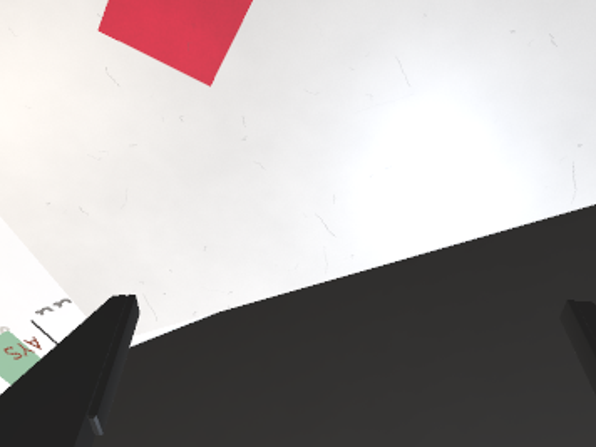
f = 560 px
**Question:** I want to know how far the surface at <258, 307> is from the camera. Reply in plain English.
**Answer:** I'd estimate 0.898 m.

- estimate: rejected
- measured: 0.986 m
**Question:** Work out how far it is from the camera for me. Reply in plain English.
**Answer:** The camera is 0.986 m from the surface at <258, 307>.

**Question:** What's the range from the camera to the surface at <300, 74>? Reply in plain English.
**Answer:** Depth: 0.268 m.

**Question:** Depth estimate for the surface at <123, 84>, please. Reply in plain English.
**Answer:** 0.275 m from the camera.

